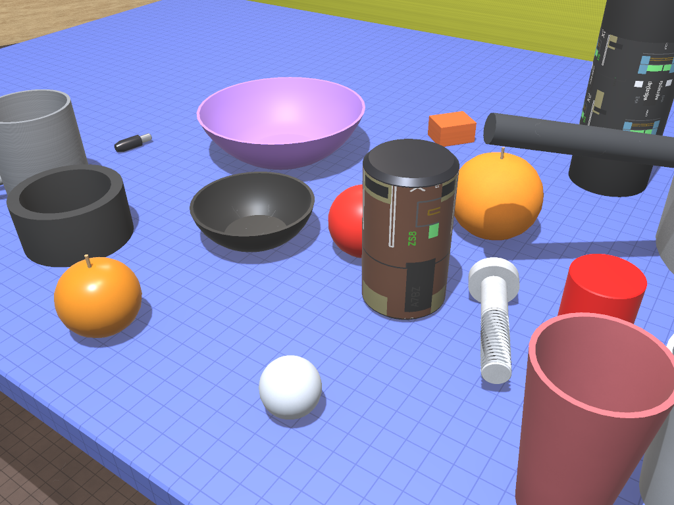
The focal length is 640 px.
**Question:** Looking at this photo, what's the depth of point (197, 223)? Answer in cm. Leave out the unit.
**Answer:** 52.9

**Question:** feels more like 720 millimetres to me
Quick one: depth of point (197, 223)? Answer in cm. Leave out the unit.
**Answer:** 52.9

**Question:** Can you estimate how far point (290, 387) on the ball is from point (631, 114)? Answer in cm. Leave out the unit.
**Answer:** 40.6

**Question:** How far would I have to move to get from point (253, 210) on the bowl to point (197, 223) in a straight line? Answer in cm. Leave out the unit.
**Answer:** 8.1

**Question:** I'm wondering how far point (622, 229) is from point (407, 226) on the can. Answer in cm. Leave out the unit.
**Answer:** 25.8

